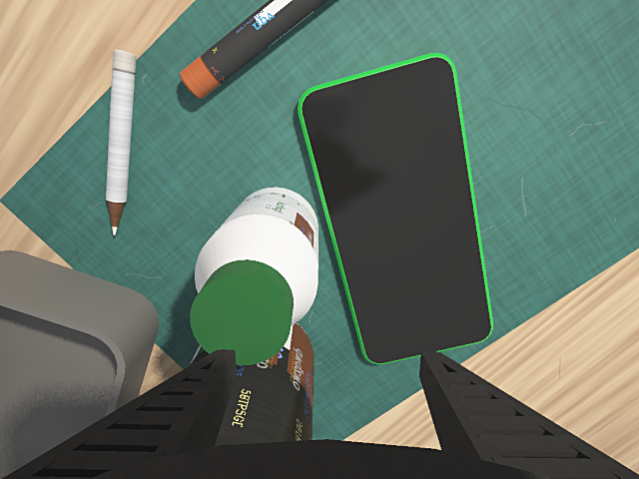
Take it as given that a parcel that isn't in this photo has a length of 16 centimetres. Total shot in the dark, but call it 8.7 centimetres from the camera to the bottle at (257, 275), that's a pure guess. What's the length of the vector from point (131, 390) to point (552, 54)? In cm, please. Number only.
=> 27.6
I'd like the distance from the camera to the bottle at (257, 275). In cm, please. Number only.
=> 11.5
